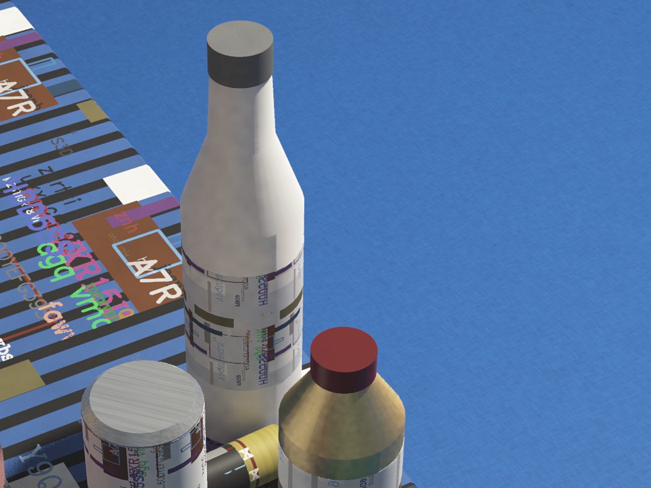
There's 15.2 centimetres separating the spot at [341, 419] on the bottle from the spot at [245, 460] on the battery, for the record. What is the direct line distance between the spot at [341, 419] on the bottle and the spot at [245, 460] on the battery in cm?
15.2
